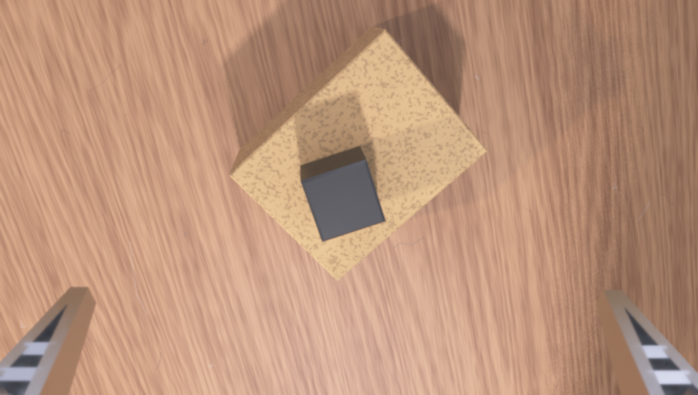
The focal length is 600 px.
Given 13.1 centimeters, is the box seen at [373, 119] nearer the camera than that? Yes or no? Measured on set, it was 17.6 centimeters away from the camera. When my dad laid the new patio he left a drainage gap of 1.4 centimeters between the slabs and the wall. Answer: No.
